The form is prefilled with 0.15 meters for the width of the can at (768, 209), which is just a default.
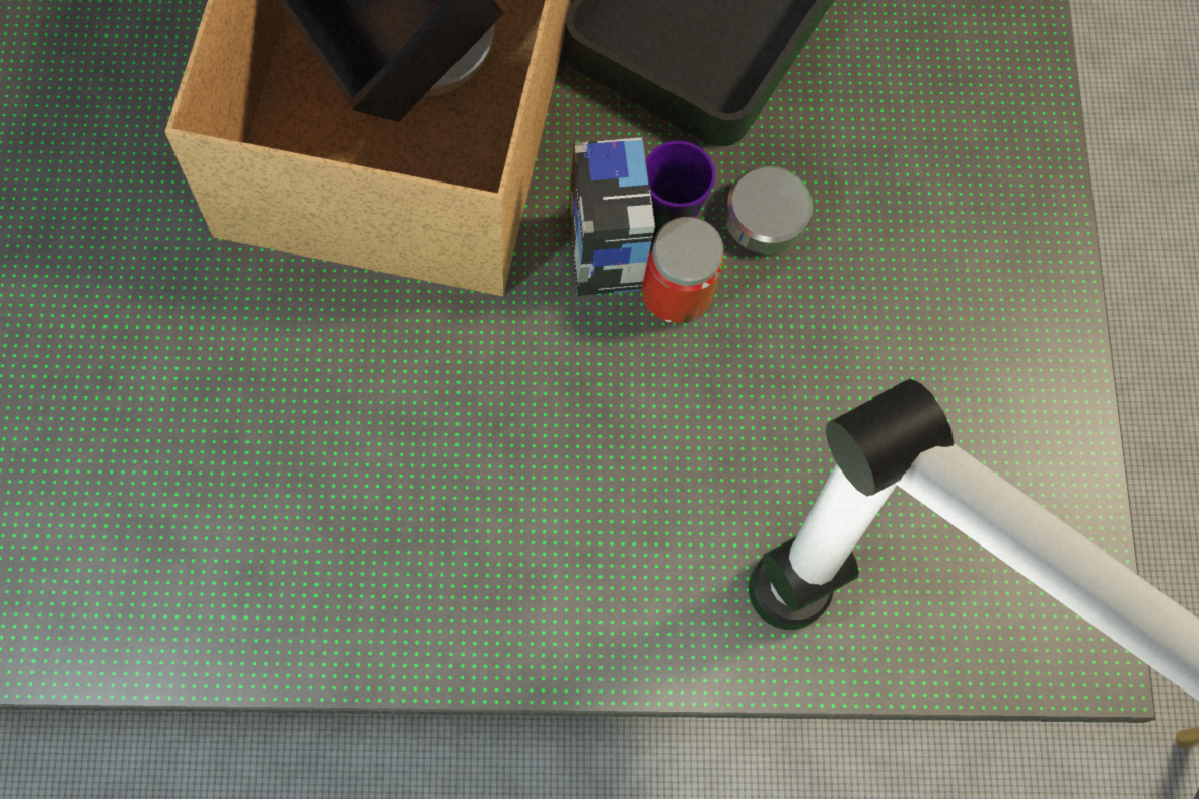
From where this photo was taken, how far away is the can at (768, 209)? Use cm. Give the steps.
Actual size ≈ 8.5 cm
Edges: (729, 190), (805, 228)
Size in pixels = √((805 - 729)² + (228 - 190)²) = 85 px
Focal length ≈ 1480 px
Distance from the camera = focal length · actual size / size in pixels = 1480 · 8.5 / 85 = 148.0 cm
